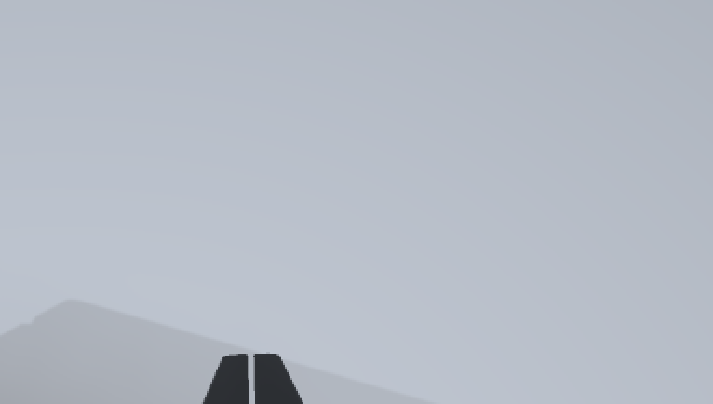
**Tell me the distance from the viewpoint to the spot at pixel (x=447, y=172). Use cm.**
19.9

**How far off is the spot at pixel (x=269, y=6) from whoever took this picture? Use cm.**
21

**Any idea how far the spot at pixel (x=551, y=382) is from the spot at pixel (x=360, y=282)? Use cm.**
4.7

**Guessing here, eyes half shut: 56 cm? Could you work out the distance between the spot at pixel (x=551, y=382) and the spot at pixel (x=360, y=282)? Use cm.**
4.7

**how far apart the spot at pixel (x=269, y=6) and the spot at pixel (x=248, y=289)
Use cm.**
7.4

